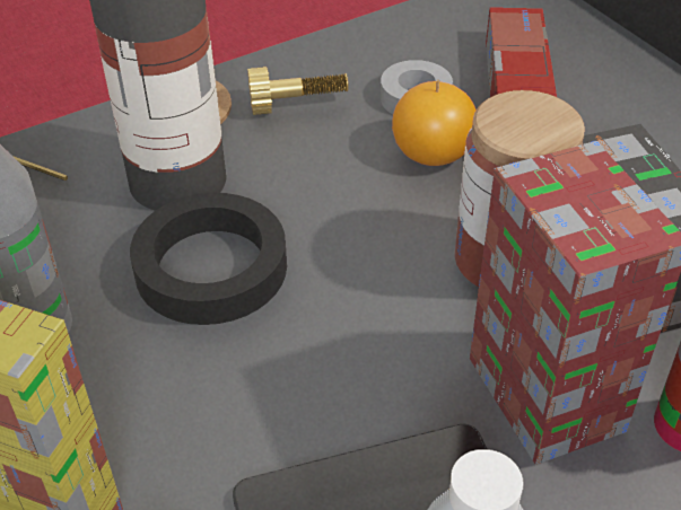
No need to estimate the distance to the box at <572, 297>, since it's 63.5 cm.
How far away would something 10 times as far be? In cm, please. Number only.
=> 635
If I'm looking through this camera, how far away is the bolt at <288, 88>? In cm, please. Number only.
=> 107.4
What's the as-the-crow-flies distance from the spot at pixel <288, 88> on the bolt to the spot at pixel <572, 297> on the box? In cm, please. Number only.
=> 52.7
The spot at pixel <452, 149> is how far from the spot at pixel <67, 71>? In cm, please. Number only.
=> 179.9
